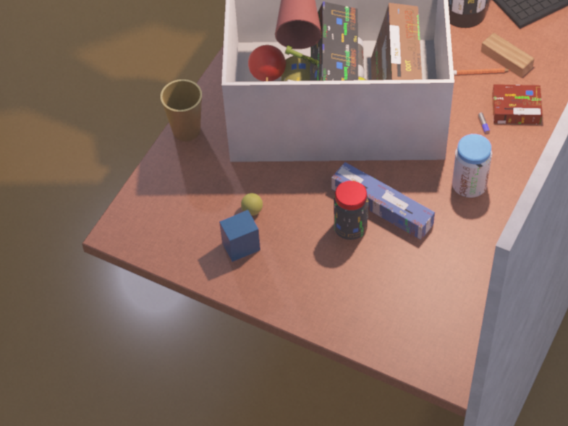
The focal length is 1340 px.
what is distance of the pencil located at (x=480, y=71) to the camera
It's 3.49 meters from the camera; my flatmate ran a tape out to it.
3.49 meters.
